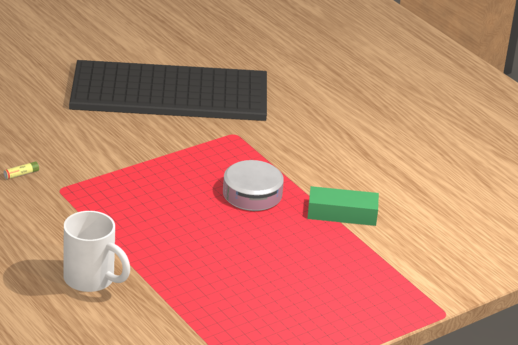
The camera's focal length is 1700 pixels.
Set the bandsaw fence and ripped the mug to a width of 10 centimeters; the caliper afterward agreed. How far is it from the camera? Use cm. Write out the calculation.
Actual size ≈ 10.0 cm (as stated)
Opposite edges: (64, 251), (123, 251)
Size in pixels = 123 - 64 = 59 px
Depth = focal length × actual size / size in pixels = 1700 × 10.0 / 59 = 288.1 cm
